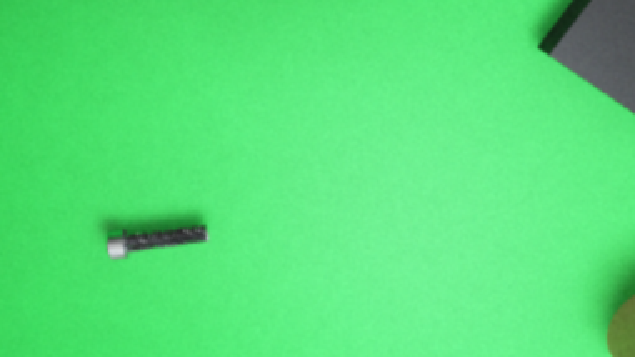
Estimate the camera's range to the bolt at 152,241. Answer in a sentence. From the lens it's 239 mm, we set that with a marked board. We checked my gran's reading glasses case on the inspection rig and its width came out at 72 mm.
The depth is 239 mm.
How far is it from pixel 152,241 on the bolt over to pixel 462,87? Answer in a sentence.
I get 112 mm.
